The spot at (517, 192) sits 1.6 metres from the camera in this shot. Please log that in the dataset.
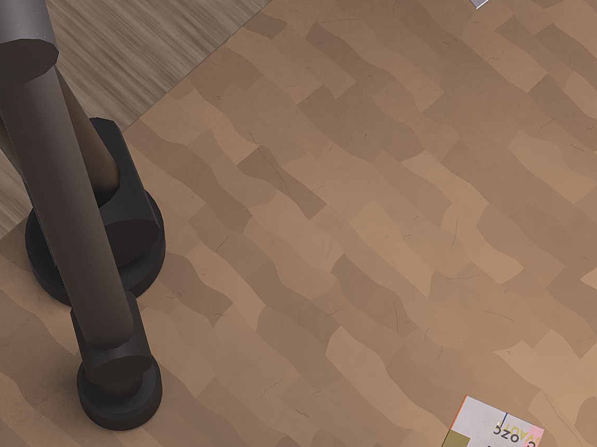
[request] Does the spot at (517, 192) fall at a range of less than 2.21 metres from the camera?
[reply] Yes
